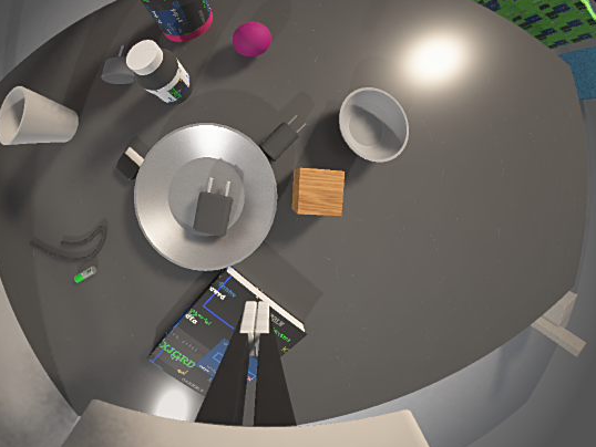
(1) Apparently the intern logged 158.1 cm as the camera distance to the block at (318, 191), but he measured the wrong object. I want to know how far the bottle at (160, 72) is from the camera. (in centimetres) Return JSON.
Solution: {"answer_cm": 16.2}
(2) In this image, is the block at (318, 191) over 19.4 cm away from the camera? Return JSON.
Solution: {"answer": true}
